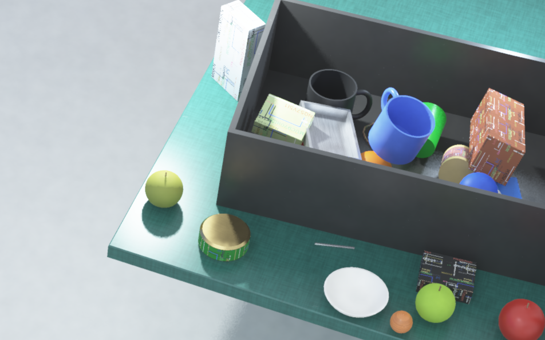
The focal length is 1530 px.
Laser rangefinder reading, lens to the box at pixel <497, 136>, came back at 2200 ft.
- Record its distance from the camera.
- It looks closer to 8.4 ft, so I'd double-check that 2200 ft.
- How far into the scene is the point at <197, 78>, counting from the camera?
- 13 ft.
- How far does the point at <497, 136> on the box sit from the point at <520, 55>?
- 0.9 ft.
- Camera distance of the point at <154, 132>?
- 12.4 ft.
